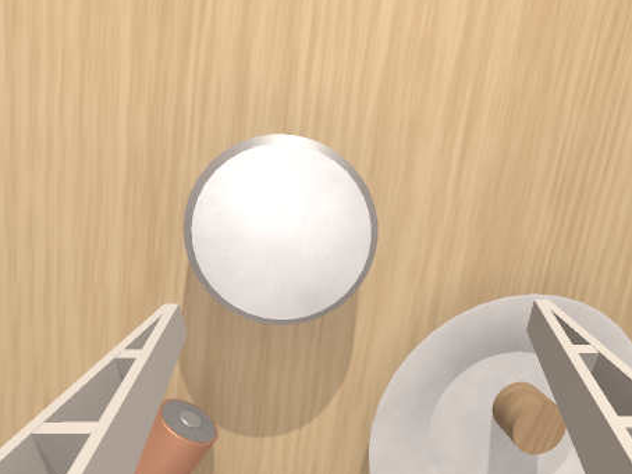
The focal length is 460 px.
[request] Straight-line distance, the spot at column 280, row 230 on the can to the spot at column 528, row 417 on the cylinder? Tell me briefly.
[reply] Somewhere around 16.7 cm.
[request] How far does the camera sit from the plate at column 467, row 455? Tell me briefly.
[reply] 26.3 cm from the camera.
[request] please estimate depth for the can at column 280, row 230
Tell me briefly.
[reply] Depth: 20.3 cm.
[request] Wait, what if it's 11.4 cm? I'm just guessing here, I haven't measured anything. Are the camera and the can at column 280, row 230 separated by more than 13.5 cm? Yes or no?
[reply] Yes
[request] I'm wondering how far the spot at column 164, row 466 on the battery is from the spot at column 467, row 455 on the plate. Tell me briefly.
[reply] About 16.9 cm, straight-line.
